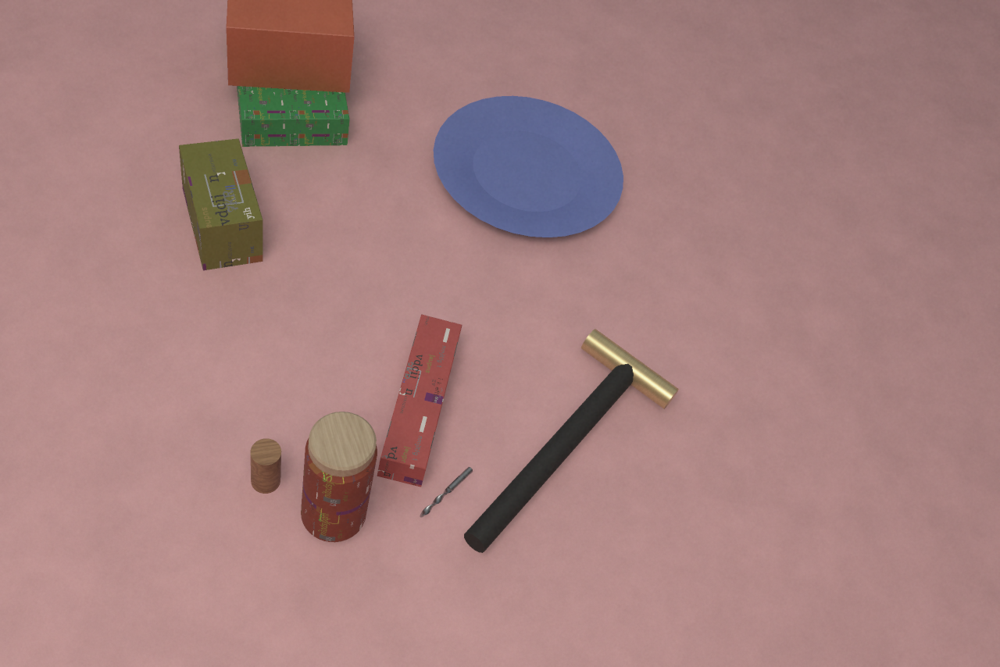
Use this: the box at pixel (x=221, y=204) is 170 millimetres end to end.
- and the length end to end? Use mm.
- 170 millimetres
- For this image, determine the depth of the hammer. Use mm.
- Roughly 1302 millimetres
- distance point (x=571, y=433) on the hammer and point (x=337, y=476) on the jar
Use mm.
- Roughly 349 millimetres
